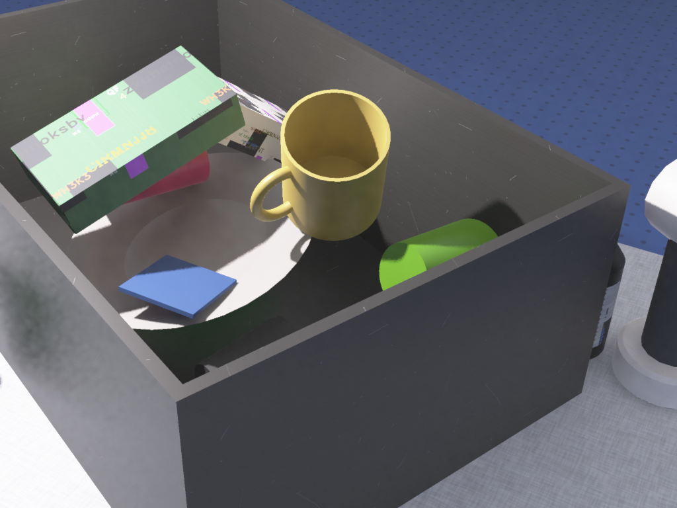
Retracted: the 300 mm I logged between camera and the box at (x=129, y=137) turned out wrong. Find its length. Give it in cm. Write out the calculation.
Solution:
Depth: about 79.1 cm
Endpoints: (40, 192), (218, 78)
Size in pixels = sqrt((218 - 40)^2 + (192 - 78)^2) = 211 px
Focal length: about 950 px
Real size = depth * size in pixels / focal length = 79.1 * 211 / 950 = 17.6 cm
